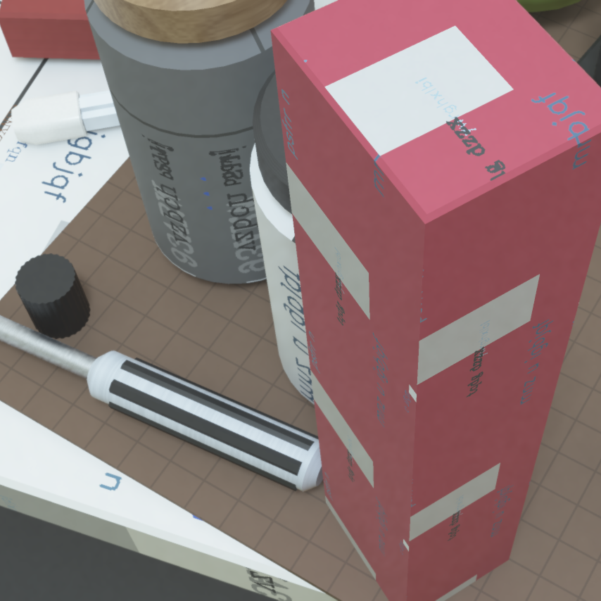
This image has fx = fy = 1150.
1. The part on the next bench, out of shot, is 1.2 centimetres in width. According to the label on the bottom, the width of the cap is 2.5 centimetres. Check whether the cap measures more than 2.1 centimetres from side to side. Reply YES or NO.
YES.
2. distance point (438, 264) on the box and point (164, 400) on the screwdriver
26.4 centimetres.
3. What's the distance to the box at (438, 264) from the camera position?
23.3 centimetres.
